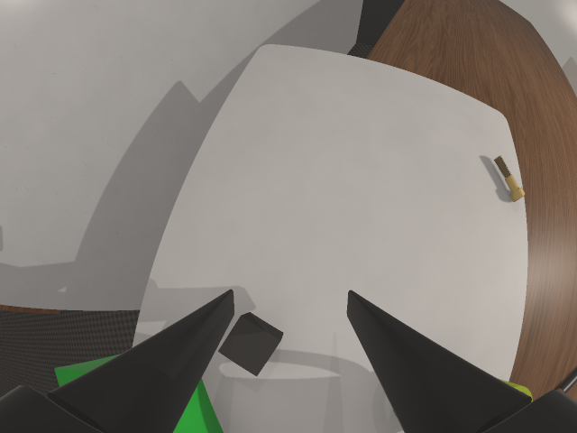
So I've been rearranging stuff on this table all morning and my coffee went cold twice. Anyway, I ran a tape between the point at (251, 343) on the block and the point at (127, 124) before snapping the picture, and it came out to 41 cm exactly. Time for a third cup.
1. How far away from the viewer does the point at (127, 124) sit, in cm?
The camera is 33.7 cm from the point at (127, 124).
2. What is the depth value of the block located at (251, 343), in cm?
13.5 cm.
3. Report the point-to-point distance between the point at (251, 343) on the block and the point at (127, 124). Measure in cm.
The answer is 41 cm.
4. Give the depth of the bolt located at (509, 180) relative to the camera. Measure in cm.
Depth: 18.2 cm.
